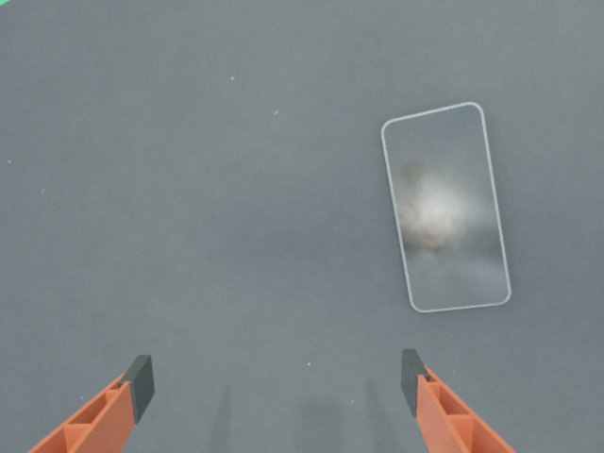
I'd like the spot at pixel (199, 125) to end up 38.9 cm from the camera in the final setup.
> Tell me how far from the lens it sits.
Roughly 35 cm from the viewpoint.
